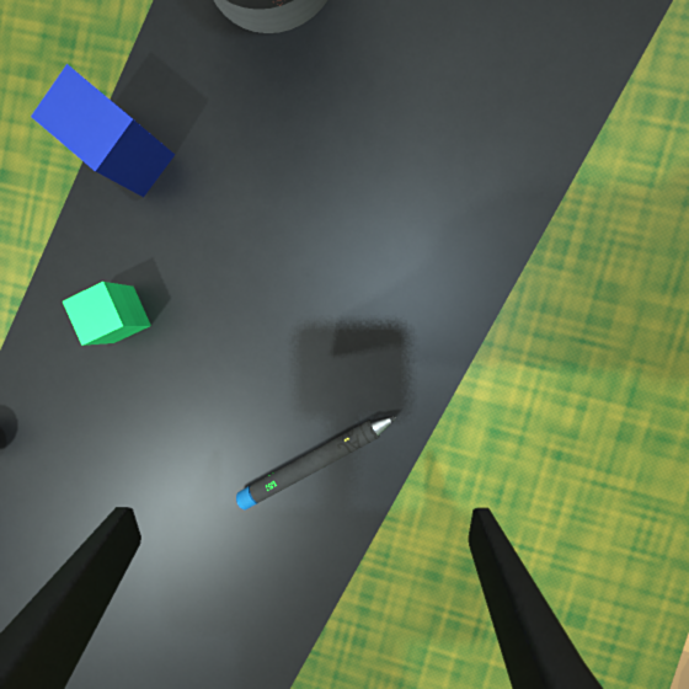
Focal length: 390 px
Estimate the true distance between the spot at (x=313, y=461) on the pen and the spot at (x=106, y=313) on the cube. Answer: 0.122 metres
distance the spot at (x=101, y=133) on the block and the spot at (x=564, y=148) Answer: 0.209 metres
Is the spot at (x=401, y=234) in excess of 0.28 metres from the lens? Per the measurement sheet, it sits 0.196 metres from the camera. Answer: no
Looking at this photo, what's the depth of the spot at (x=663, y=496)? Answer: 0.193 metres
